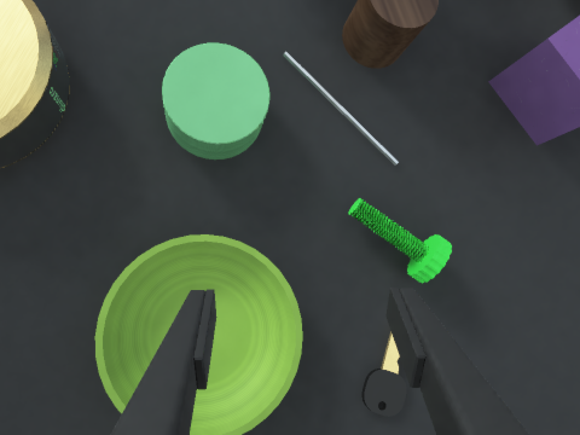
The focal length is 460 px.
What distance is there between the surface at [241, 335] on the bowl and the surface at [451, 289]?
110 millimetres
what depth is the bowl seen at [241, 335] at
209 millimetres
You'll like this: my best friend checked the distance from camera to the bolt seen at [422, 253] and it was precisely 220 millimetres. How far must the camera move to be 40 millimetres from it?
180 millimetres
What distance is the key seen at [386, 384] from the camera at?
220 millimetres
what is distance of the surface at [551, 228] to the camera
256 millimetres
